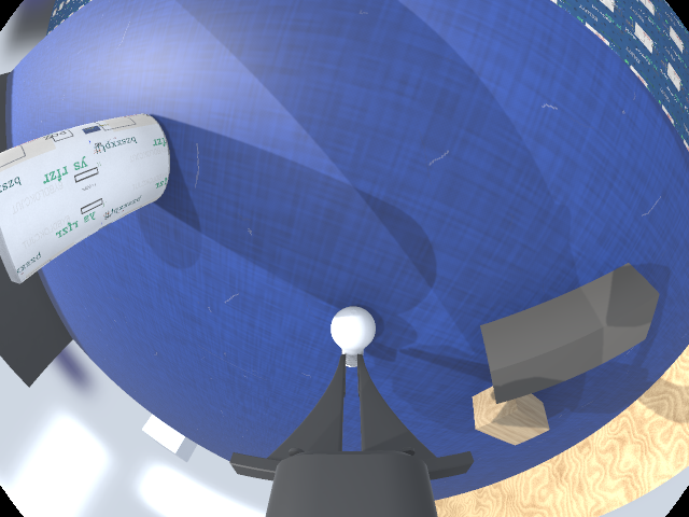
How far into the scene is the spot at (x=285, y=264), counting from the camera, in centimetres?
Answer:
That's 15.2 cm.
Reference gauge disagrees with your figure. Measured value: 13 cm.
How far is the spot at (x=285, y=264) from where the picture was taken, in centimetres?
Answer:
13 cm.
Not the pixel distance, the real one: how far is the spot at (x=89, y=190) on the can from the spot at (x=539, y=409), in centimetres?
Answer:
I get 30.6 cm.
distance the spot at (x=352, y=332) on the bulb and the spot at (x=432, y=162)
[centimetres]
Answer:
8.1 cm
